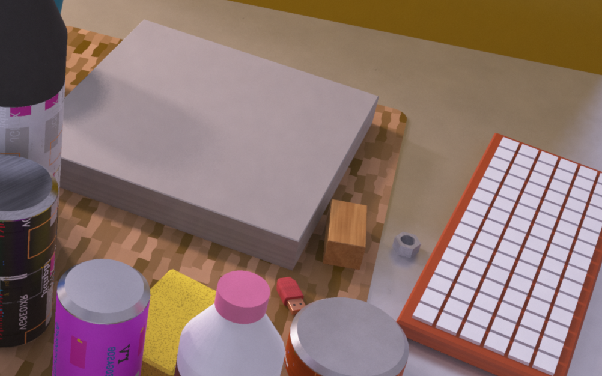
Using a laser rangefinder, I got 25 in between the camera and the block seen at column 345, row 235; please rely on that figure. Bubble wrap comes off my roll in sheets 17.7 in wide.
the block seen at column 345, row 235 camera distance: 25 in
